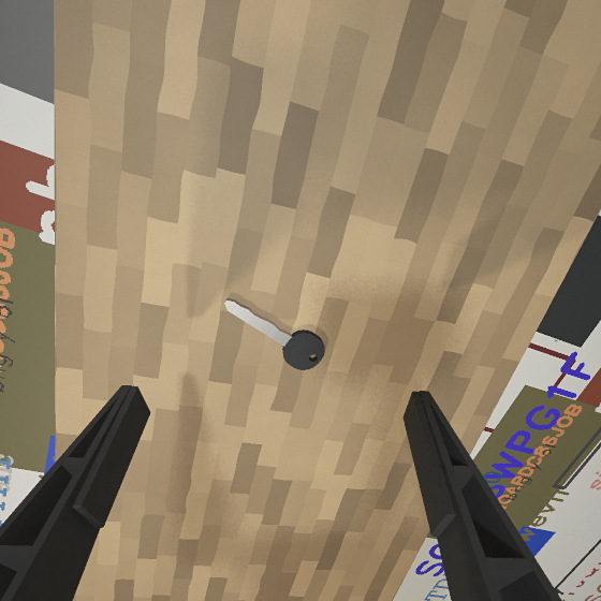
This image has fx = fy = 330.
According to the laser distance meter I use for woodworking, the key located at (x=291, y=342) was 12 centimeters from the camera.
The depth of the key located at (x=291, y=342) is 12 centimeters.
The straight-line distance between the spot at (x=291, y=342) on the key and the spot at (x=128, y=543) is 12.6 centimeters.
